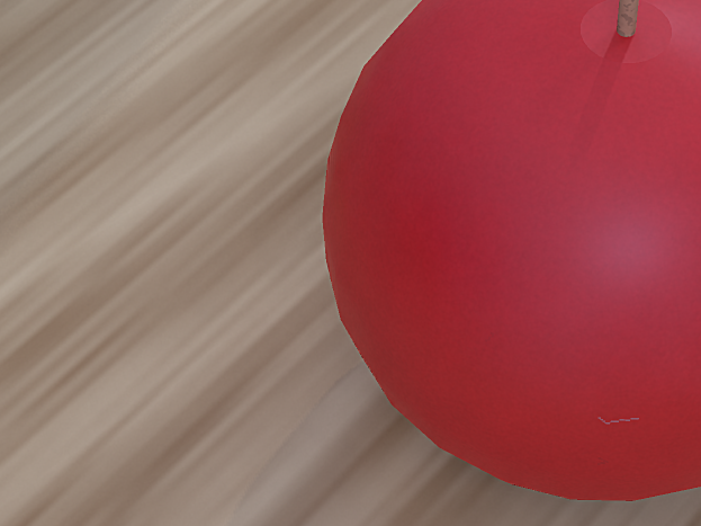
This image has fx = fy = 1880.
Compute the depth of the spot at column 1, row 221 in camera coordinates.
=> 33 cm
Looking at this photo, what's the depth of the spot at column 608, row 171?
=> 23.5 cm
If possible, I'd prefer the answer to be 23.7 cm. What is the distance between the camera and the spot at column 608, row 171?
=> 23.5 cm
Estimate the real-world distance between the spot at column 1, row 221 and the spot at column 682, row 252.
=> 14 cm
